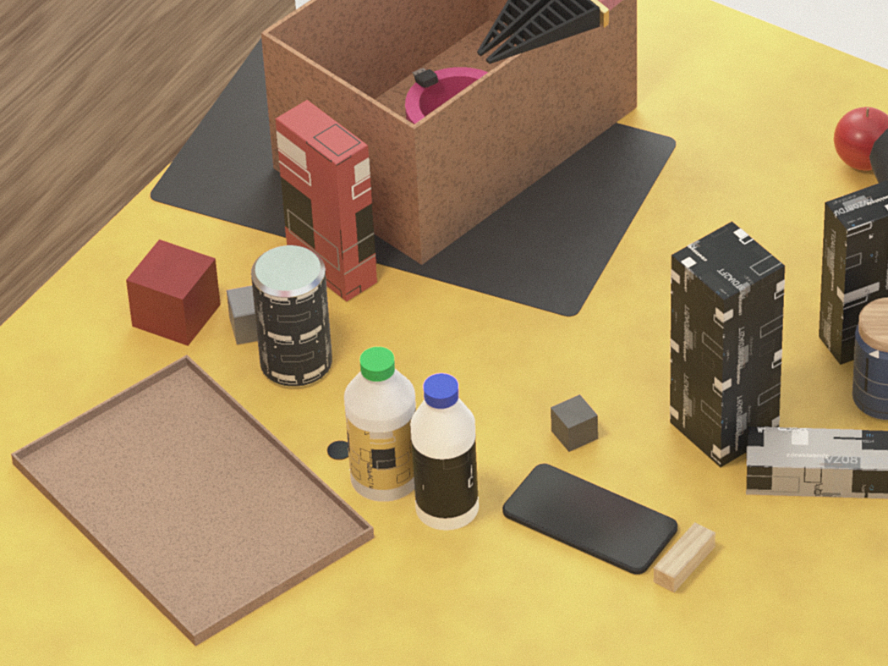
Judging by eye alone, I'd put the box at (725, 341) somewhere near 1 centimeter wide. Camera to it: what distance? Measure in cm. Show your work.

True span ~ 9.7 cm
Edges: (671, 343), (781, 344)
Apparent span = sqrt((781 - 671)**2 + (344 - 343)**2) = 110 px
Focal length ~ 3810 px
Distance = focal length * true span / apparent span = 3810 * 9.7 / 110 = 336.0 cm
